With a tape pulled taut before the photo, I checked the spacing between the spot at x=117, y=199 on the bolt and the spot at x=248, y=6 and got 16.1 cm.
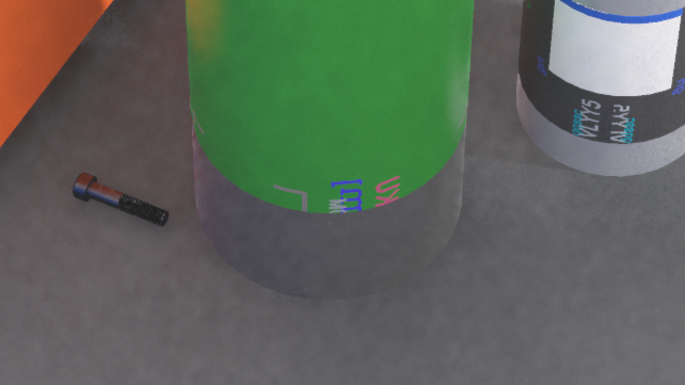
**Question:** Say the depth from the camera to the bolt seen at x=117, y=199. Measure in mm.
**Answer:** ~1211 millimetres.

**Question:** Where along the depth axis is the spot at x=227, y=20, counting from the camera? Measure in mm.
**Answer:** ~1087 millimetres.

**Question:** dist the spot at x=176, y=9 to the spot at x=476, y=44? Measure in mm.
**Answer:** ~120 millimetres.

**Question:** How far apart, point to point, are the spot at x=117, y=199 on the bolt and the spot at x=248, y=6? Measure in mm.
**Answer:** 161 millimetres.

